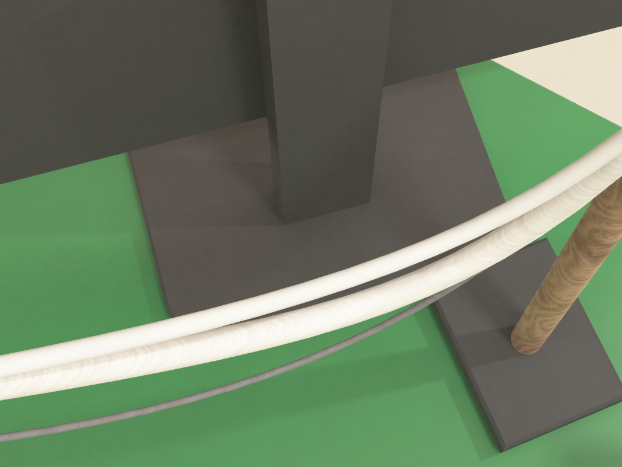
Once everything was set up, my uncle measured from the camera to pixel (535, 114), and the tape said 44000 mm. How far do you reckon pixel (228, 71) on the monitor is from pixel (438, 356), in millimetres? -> About 225 mm.
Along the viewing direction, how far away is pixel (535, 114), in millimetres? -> That 44000 mm doesn't fit this picture. I'd estimate 708 mm.
